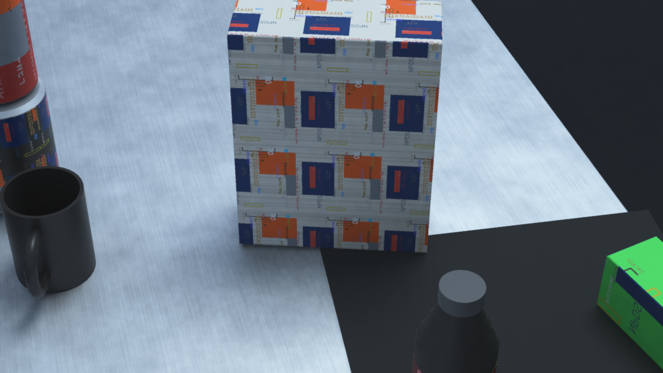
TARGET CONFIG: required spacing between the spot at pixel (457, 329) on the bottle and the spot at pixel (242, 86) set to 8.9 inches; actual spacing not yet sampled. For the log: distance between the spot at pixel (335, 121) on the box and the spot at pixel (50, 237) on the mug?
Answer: 9.5 inches.
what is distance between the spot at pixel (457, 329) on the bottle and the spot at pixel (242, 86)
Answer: 10.8 inches.
